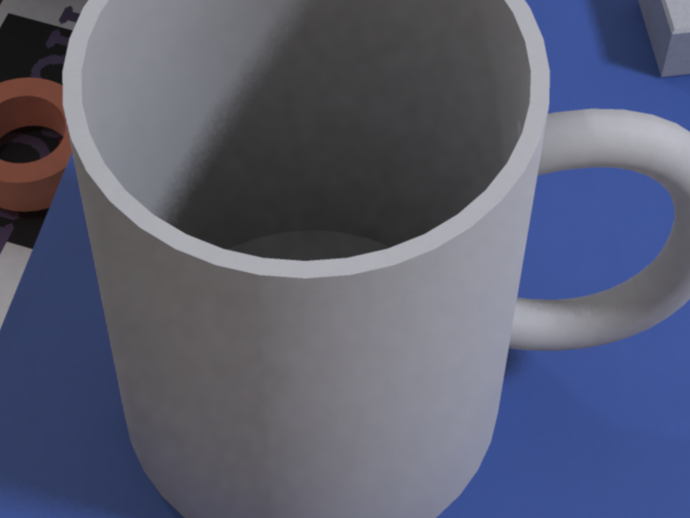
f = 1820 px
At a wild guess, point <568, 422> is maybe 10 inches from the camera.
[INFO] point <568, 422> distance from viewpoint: 15 inches
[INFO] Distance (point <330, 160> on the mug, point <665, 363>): 3 inches
